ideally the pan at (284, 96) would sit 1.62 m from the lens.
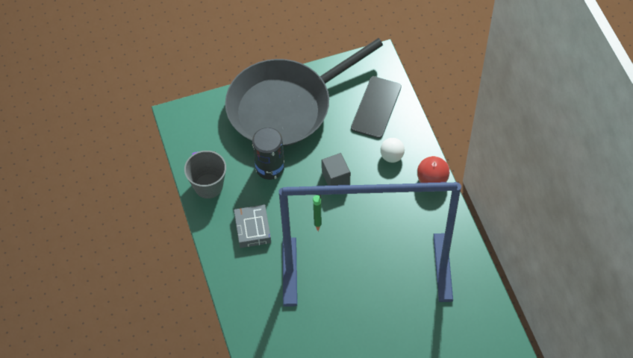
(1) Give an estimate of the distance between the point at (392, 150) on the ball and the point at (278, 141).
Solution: About 0.26 m
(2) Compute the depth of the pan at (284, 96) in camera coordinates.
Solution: About 2.74 m
